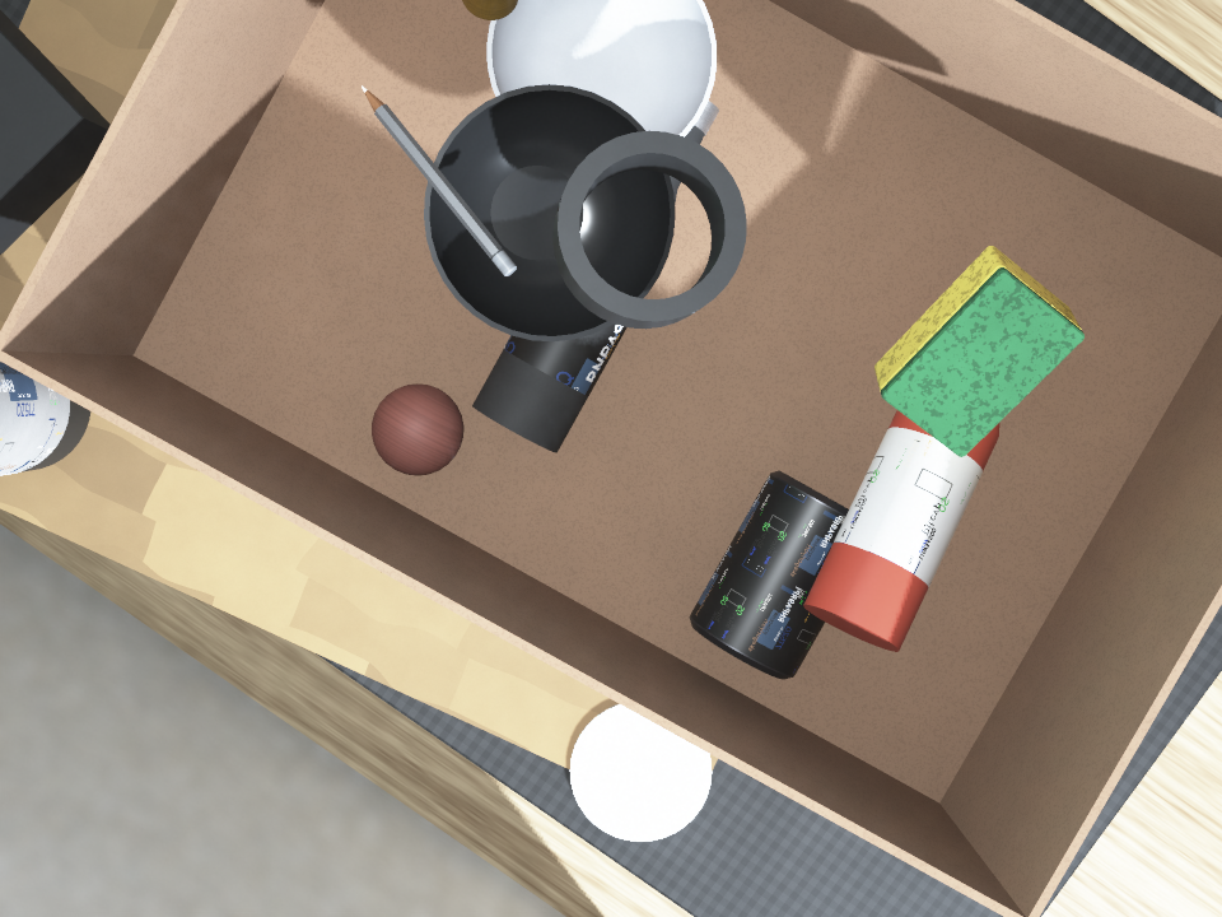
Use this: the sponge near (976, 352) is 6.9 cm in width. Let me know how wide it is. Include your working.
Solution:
True size ≈ 6.9 cm (your figure)
So the width is 6.9 cm.
